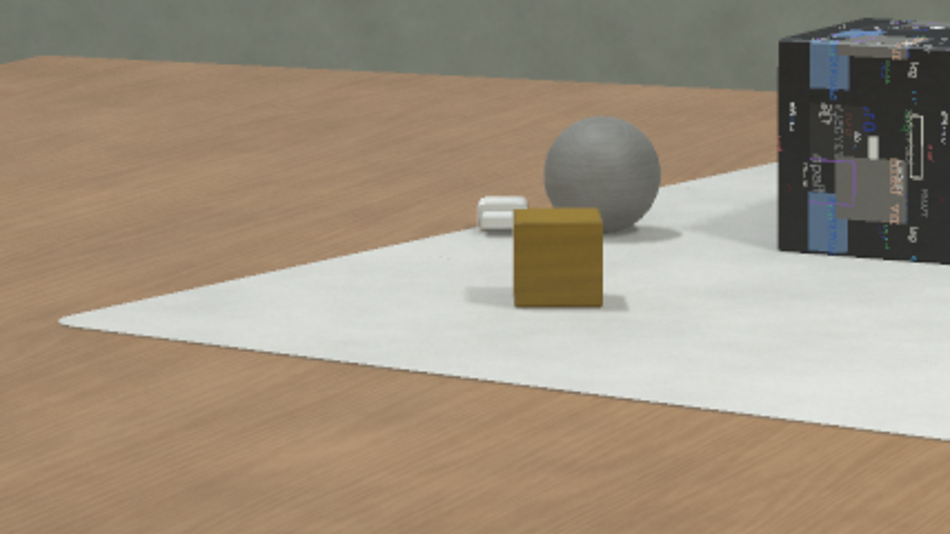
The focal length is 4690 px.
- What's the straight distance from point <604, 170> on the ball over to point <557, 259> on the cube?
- approximately 0.13 metres
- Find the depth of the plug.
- approximately 1.59 metres
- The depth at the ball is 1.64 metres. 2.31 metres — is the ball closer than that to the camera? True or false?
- true
